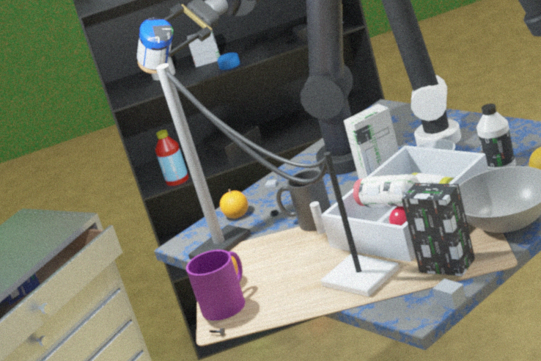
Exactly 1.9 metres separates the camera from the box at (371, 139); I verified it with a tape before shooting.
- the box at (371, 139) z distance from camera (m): 1.9
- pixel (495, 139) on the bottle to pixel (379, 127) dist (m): 0.2
